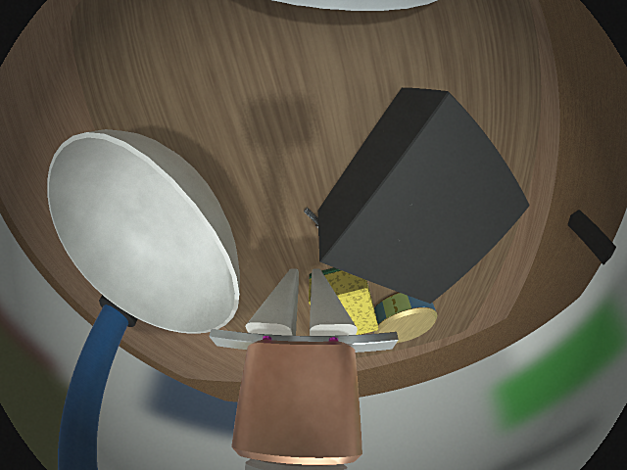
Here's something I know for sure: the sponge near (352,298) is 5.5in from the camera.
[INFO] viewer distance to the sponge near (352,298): 5.5in
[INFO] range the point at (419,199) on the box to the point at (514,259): 7.9in
